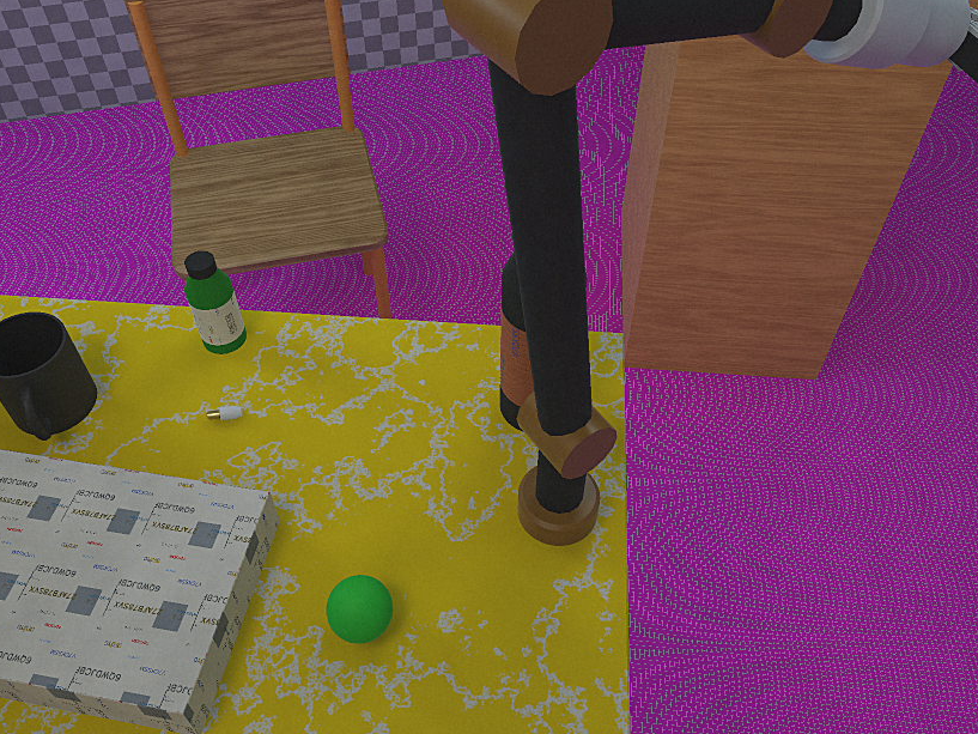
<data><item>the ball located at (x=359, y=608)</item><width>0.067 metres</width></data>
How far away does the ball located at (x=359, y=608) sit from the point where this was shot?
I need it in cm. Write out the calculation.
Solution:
Actual size = 6.7 cm (your figure)
Opposite edges: (326, 609), (392, 609)
Apparent size = 392 - 326 = 66 px
Focal length ≈ 900 px
Depth = focal length × actual size / apparent size = 900 × 6.7 / 66 = 91.4 cm
